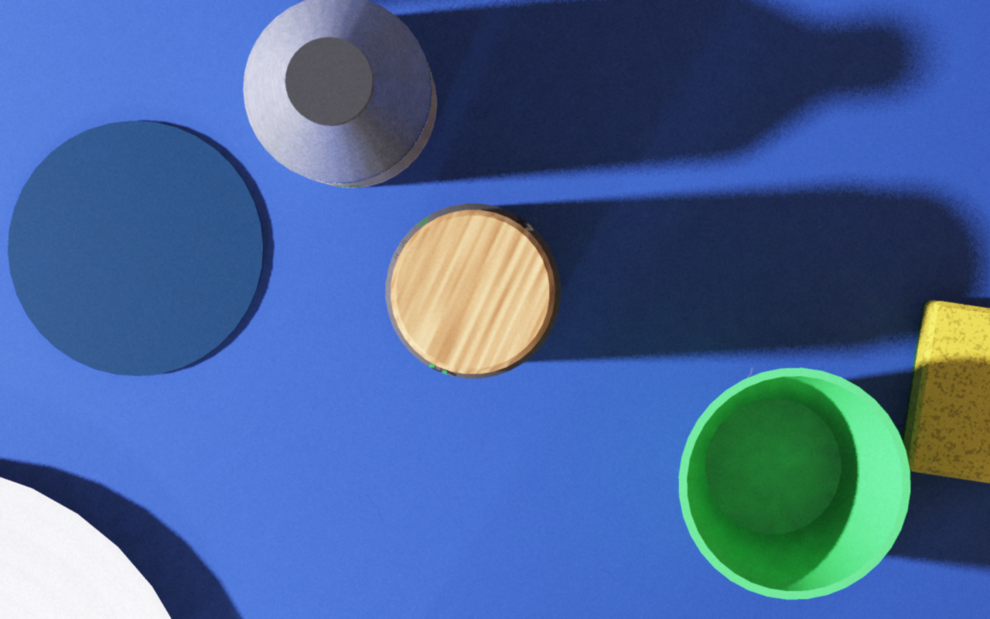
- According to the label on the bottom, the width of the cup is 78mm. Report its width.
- 78mm
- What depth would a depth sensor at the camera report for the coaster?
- 1084mm
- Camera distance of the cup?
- 1086mm
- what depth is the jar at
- 954mm
